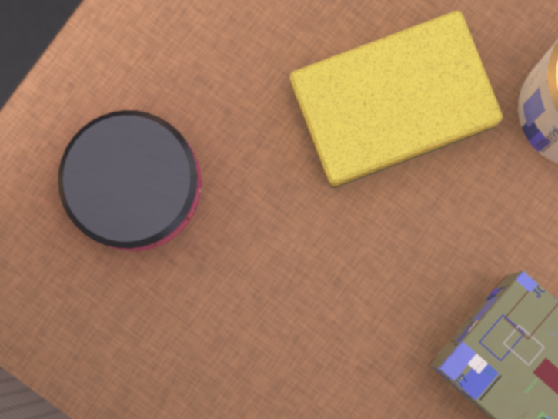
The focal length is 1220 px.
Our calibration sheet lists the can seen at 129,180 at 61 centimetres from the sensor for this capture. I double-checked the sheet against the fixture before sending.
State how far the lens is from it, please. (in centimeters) That's given as 61 centimeters.
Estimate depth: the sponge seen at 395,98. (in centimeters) 61.6 centimeters.
